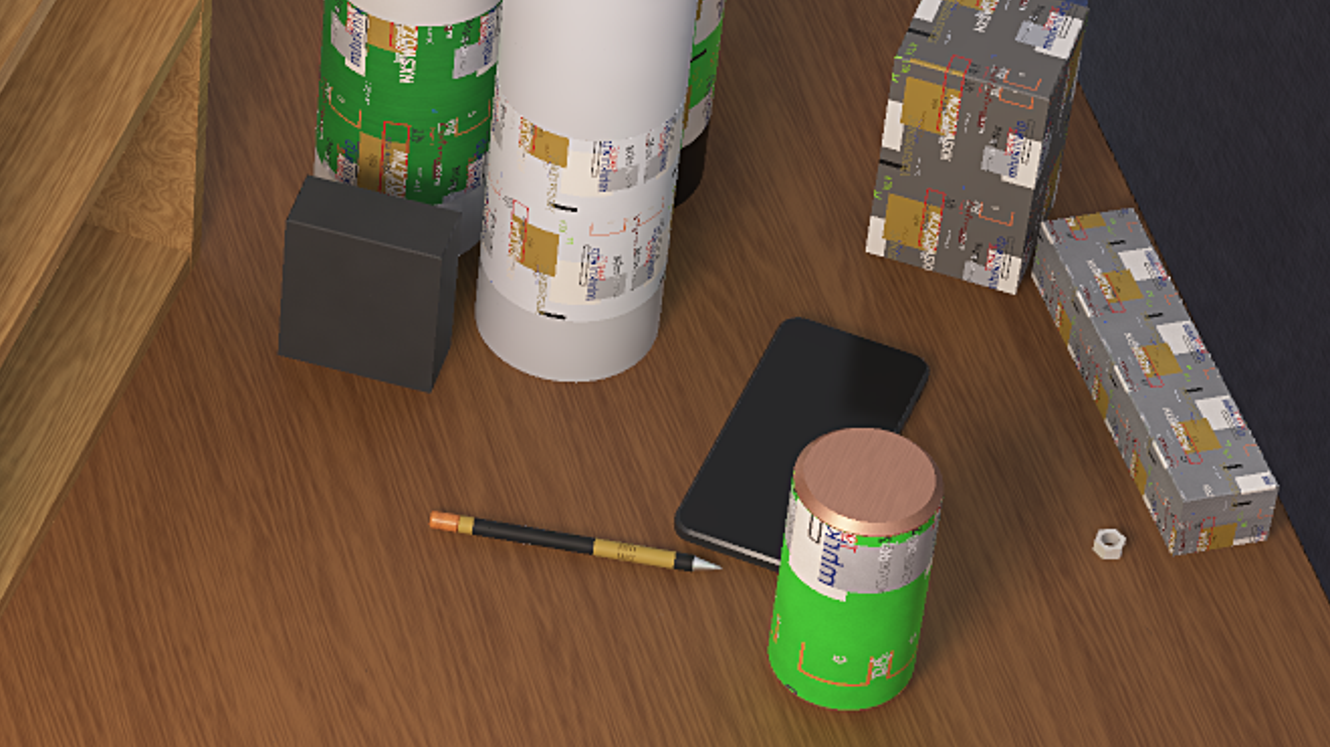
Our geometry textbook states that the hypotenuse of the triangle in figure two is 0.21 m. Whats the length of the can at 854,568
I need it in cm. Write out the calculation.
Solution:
Depth ~ 266.8 cm
Edge pixels: (835, 710), (876, 428)
Span in the image = sqrt((876 - 835)**2 + (710 - 428)**2) = 285 px
Focal length ~ 6020 px
Physical span = depth * span in the image / focal length = 266.8 * 285 / 6020 = 12.6 cm
